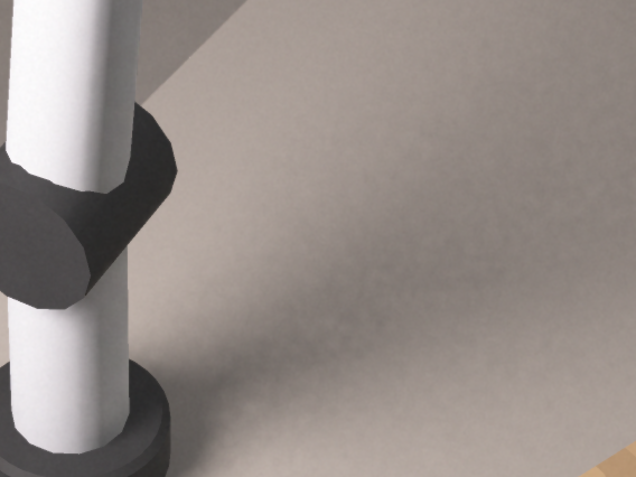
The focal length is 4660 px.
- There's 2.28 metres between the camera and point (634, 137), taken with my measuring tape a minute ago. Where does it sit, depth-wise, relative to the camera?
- The stated value is 2.28 metres.
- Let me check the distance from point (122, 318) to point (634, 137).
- I get 0.35 metres.
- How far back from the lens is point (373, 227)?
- It's 2.23 metres away.
